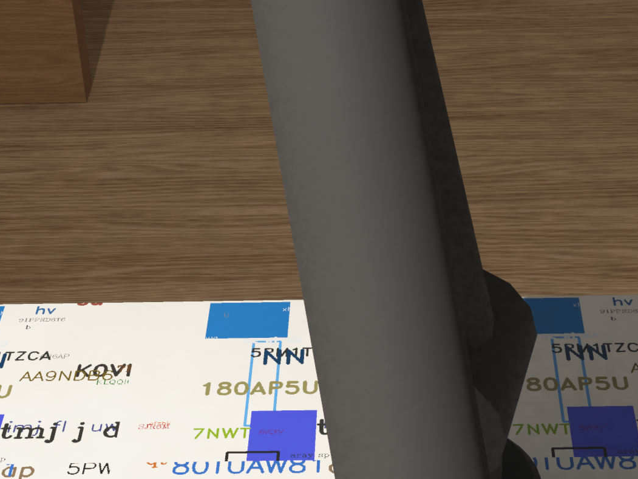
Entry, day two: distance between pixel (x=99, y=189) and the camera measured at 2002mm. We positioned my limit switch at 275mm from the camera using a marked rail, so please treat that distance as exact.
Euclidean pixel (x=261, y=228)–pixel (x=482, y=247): 268mm.
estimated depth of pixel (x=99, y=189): 2002mm.
